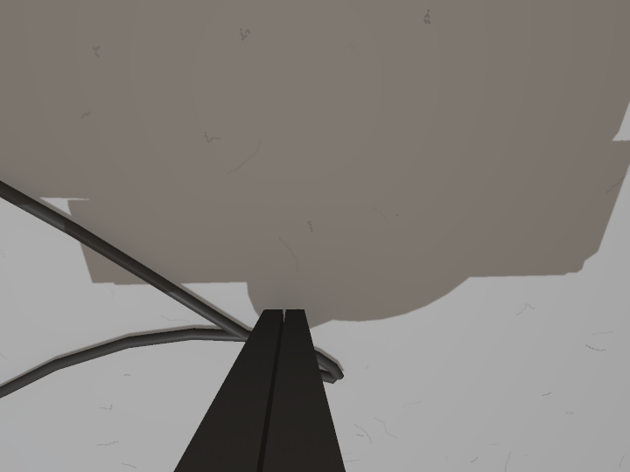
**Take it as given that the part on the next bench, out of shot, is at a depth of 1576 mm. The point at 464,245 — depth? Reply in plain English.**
It's roughly 104 mm from the lens.

